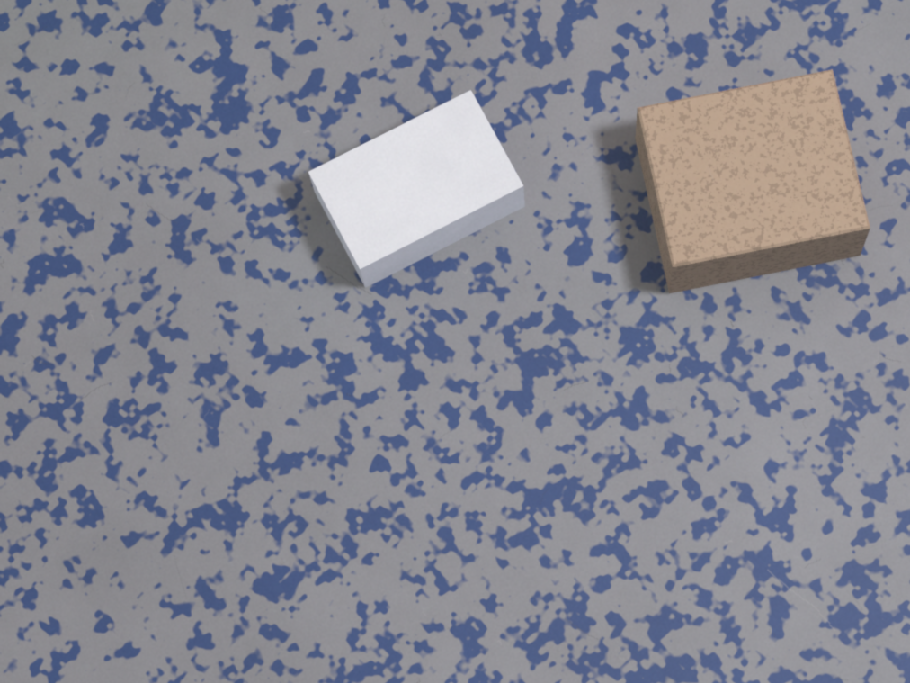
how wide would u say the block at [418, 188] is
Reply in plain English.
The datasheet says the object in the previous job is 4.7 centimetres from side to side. roughly 4.3 centimetres
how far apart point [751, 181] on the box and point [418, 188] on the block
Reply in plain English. They're about 11 centimetres apart.
